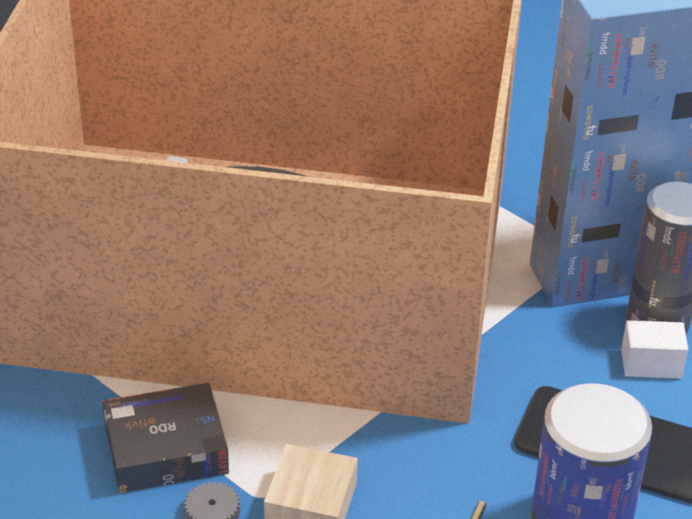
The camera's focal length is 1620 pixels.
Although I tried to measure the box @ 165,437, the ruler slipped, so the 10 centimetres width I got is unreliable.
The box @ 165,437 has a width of 8 centimetres.
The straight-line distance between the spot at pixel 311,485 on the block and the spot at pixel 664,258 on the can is 34 centimetres.
